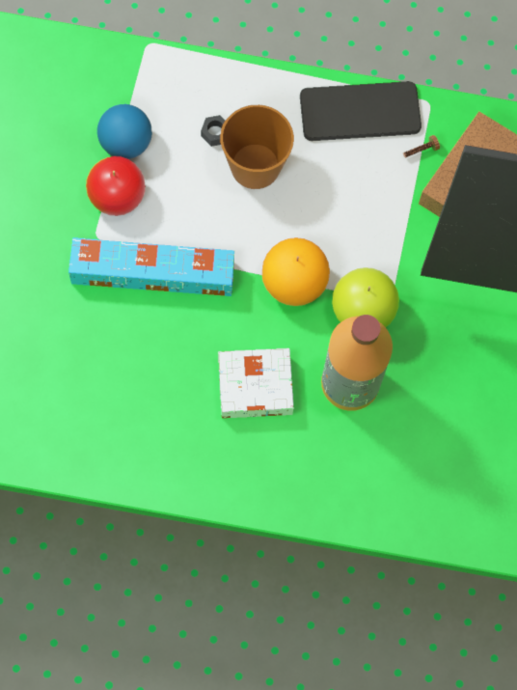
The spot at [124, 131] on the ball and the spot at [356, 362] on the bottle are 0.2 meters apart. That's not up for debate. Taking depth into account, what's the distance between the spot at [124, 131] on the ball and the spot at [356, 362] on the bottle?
0.2 meters.
